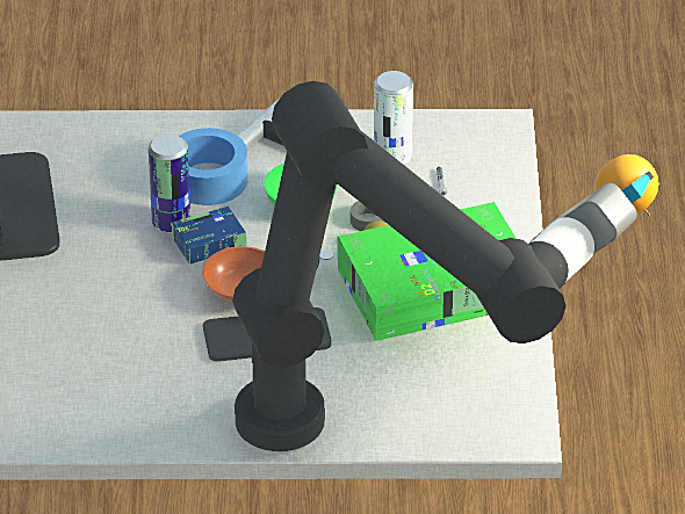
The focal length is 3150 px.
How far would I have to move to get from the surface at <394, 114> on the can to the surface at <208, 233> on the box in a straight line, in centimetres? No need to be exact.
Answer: around 31cm
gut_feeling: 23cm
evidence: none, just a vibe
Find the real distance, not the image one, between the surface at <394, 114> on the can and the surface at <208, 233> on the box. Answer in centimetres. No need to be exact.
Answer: around 31cm
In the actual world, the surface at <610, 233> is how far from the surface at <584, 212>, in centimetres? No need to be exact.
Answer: around 4cm
